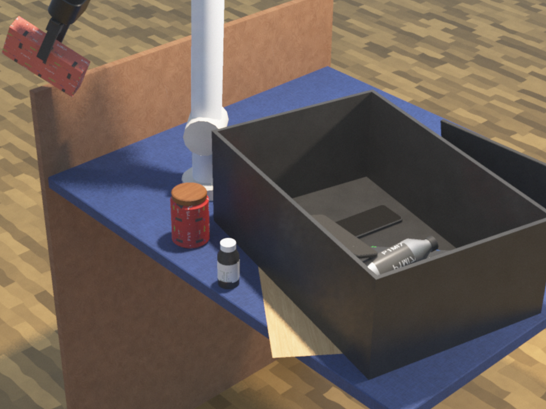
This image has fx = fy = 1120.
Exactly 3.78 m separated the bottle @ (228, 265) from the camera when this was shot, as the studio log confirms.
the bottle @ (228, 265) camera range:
3.78 m
